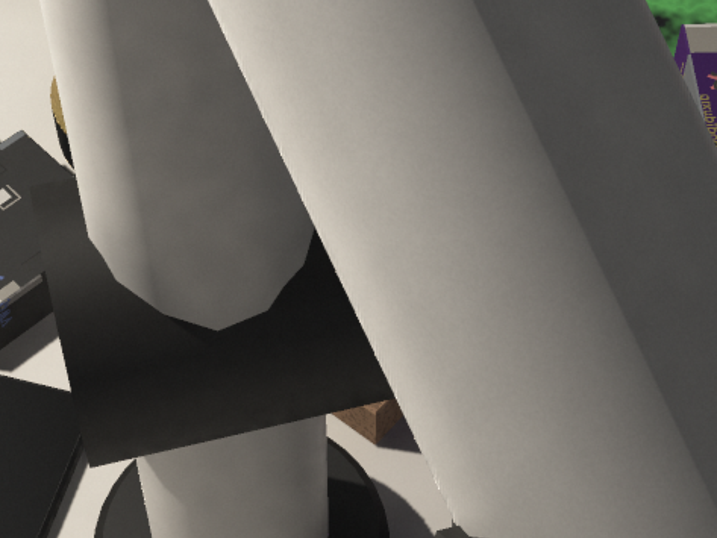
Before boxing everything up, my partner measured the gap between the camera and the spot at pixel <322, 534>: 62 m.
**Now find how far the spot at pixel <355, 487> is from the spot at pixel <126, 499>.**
9 centimetres

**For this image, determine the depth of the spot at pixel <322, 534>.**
Roughly 62 centimetres. The 62 m figure must have the wrong number or unit.

